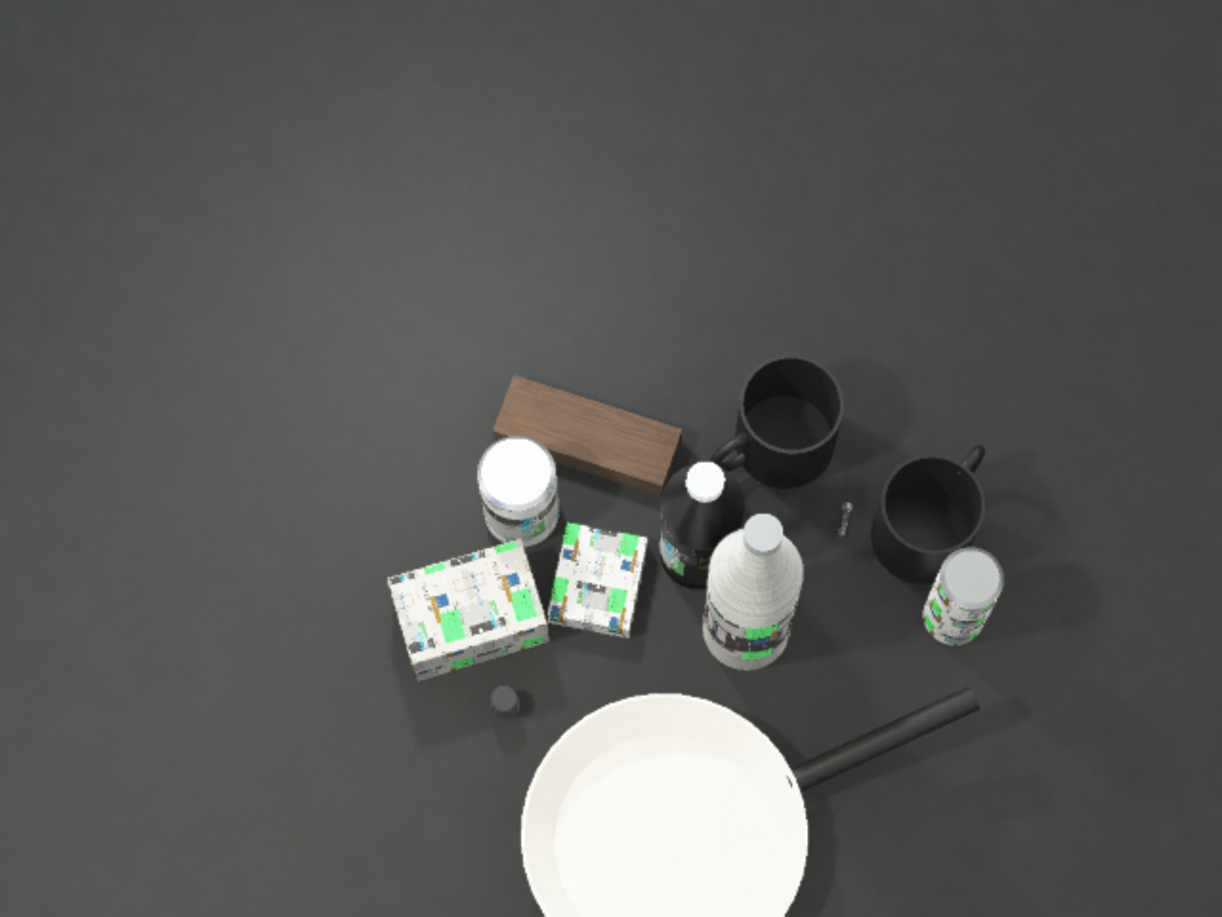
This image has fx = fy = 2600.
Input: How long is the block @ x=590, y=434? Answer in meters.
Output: roughly 0.16 m
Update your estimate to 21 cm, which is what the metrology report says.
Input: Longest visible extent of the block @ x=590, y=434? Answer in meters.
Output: 0.21 m
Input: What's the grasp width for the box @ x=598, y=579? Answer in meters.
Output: roughly 0.09 m
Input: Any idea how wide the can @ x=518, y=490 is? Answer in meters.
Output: roughly 0.08 m
